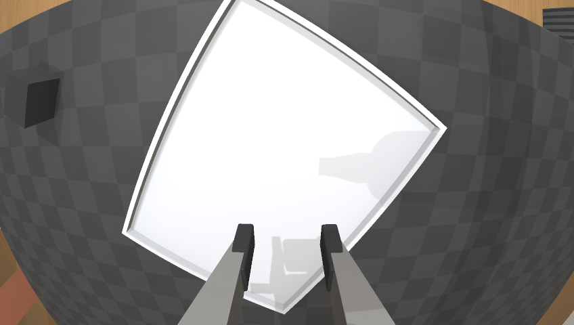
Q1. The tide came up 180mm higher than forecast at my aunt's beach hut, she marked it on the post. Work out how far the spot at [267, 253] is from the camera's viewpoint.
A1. approximately 234mm

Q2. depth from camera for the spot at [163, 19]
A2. approximately 165mm

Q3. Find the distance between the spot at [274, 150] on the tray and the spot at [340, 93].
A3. approximately 64mm

